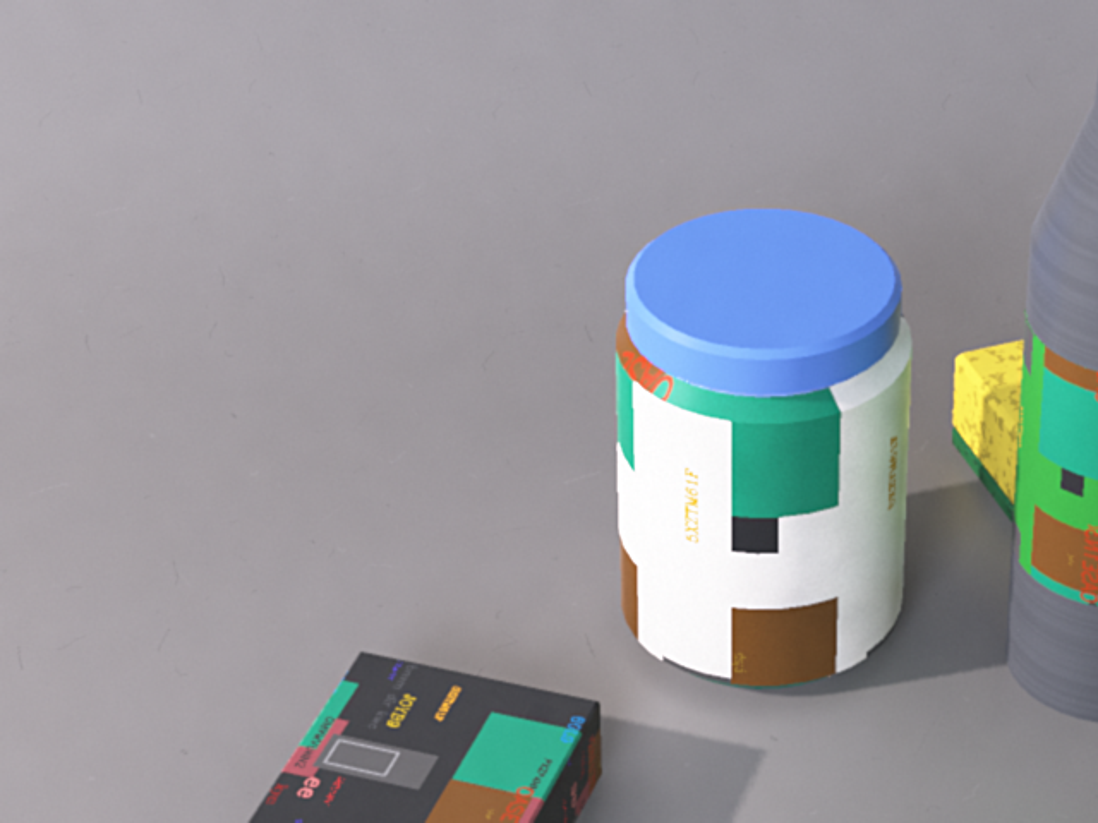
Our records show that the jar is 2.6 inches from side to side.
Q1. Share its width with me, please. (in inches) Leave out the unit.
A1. 2.6

